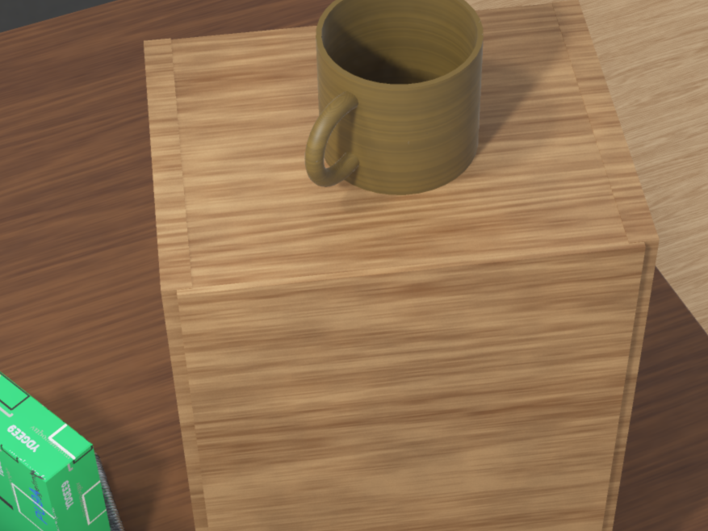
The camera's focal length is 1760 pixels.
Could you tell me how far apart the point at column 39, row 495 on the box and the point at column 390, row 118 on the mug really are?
0.345 metres
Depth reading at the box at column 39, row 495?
1.072 metres
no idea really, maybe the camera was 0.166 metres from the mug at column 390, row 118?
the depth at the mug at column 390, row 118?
0.906 metres
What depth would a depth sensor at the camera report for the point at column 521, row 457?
1.04 metres
